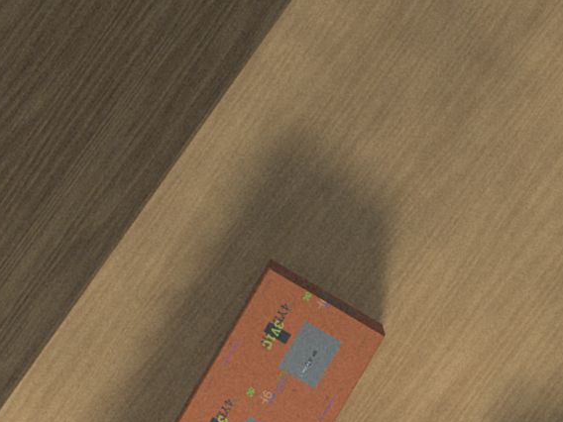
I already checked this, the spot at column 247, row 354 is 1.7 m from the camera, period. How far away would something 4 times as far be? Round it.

6.8 m

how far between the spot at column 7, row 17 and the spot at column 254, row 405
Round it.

around 1 m

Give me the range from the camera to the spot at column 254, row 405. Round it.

around 1.7 m

